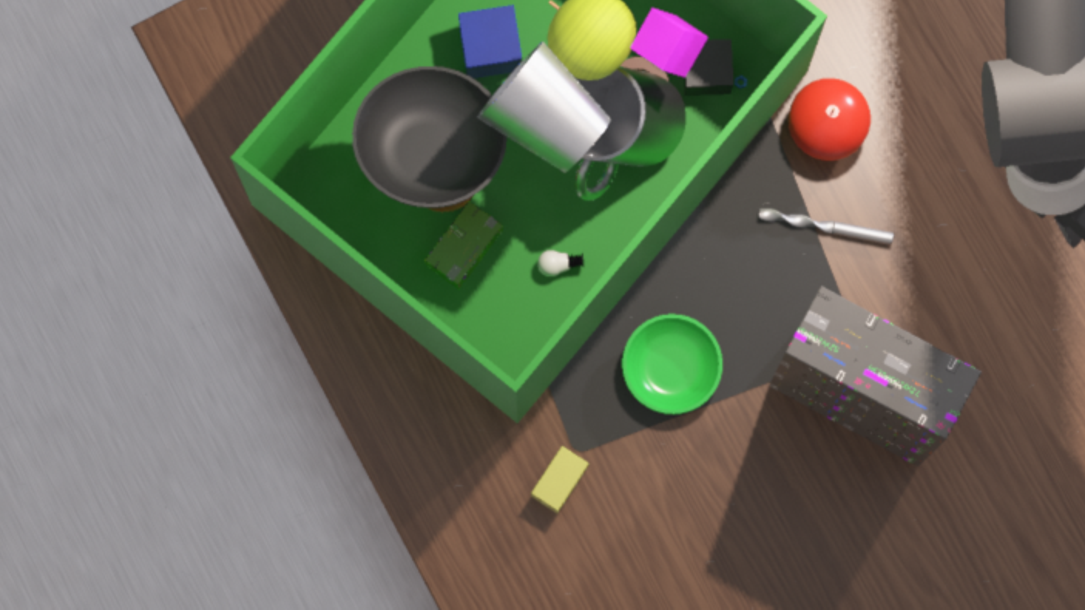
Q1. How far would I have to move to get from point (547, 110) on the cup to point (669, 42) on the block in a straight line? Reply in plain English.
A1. That's roughly 0.12 meters.

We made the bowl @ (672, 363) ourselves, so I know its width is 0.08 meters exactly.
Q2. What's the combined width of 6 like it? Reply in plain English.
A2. Going by the figure you gave, it's 0.48 meters.

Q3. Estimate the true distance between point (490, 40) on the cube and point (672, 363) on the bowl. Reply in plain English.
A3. It comes to 0.31 meters.

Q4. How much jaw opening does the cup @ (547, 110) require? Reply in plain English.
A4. 0.08 meters wide.

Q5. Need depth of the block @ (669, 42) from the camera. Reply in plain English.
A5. The camera is 2.78 meters from the block @ (669, 42).

